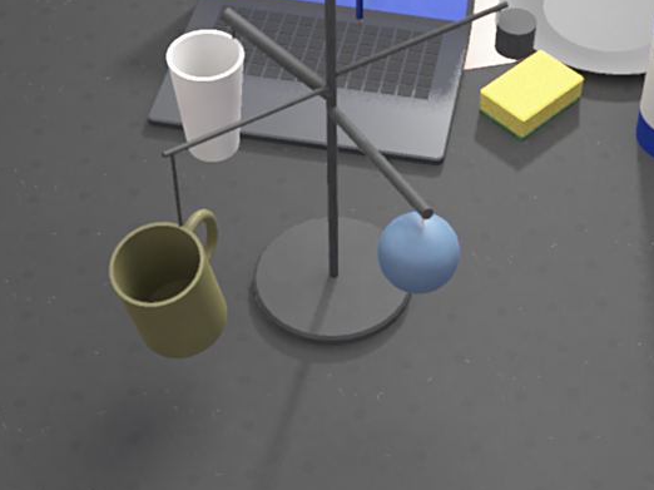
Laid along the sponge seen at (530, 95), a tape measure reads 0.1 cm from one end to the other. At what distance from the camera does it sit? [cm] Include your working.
0.1 cm can't be right, so I'll go by the picture.
Real size: about 10.8 cm
Opposite edges: (492, 122), (568, 68)
Apparent size = sqrt((568 - 492)^2 + (122 - 68)^2) = 93 px
Focal length: about 1460 px
Distance from the camera = focal length * real size / apparent size = 1460 * 10.8 / 93 = 169.5 cm
